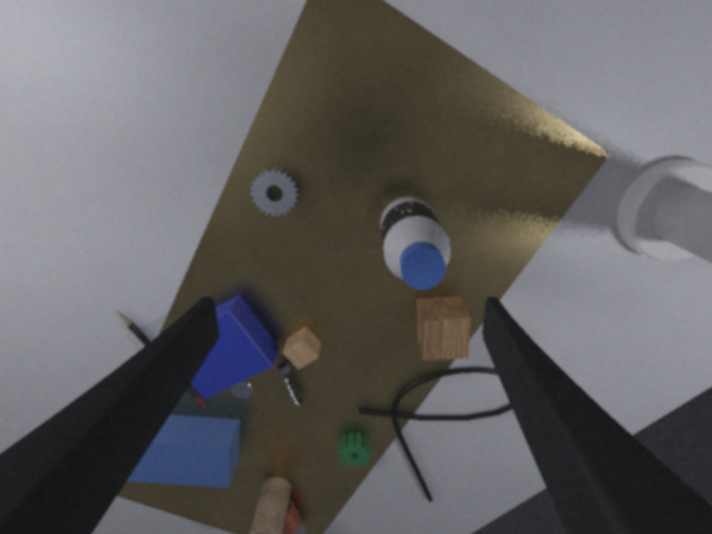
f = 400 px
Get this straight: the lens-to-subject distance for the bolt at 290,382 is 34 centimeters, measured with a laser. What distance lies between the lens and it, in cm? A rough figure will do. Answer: 34
